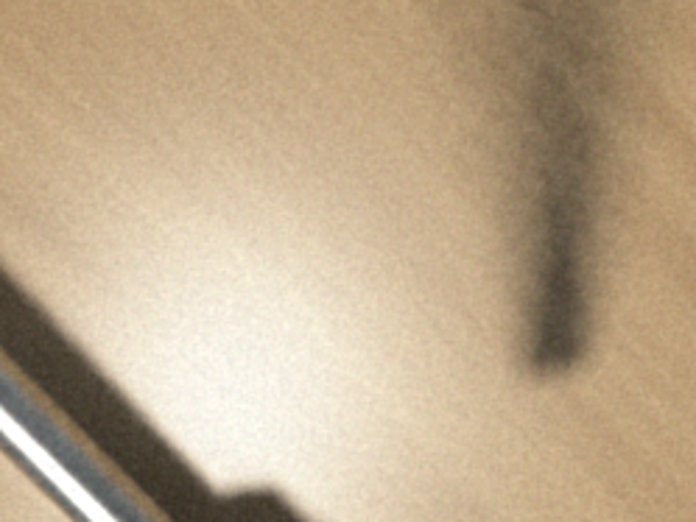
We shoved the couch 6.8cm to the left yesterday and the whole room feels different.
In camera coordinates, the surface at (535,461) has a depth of 14.7cm.
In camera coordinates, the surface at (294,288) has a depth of 13.4cm.
